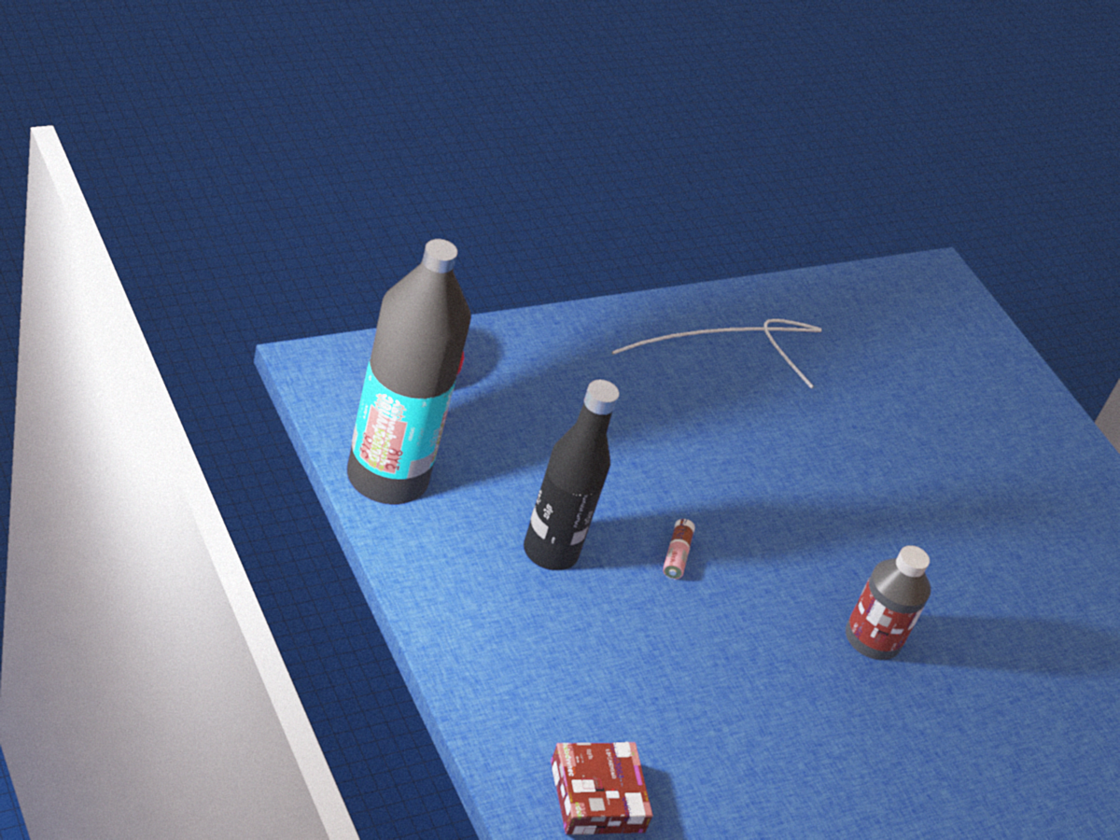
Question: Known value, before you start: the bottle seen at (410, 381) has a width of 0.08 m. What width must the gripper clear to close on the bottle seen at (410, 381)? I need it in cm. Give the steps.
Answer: True span ~ 8.0 cm, as given
So the width is 8.0 cm.
